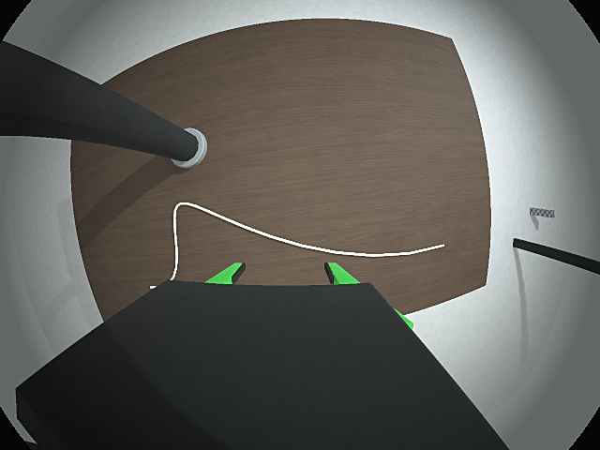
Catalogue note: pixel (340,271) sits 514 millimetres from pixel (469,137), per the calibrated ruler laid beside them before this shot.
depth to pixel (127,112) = 147 millimetres.
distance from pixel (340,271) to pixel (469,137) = 514 millimetres.
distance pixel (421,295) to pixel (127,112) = 594 millimetres.
